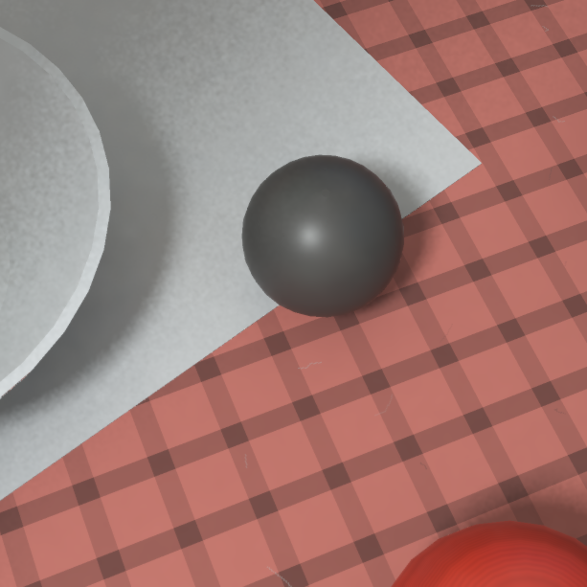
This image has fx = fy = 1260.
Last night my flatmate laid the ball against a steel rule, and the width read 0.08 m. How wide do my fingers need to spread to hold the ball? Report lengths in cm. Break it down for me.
Actual span = 8.0 cm (as stated)
So the width is 8.0 cm.
